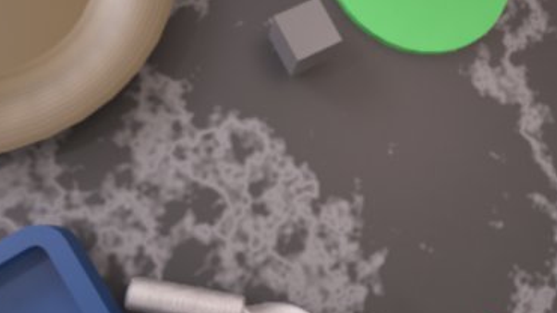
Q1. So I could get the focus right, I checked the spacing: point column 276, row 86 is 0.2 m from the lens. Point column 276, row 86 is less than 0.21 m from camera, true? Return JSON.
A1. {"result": true}

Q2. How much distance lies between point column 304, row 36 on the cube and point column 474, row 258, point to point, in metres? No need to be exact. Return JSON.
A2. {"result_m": 0.11}

